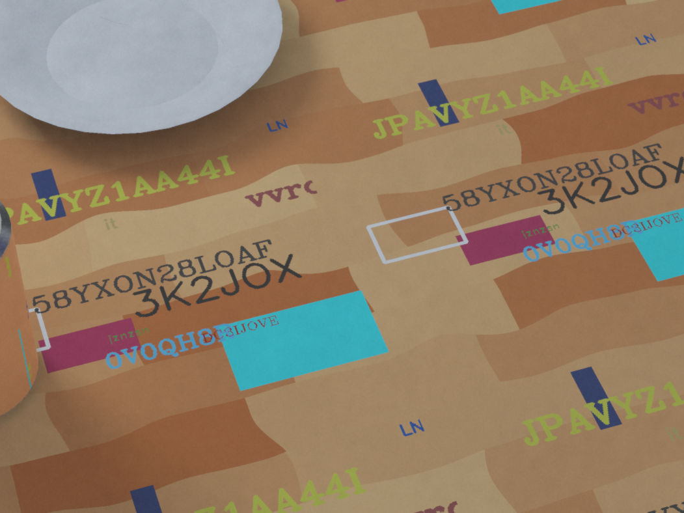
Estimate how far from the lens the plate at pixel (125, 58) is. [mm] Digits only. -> 1164
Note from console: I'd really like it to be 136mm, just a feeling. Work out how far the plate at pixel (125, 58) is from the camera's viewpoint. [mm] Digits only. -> 1164
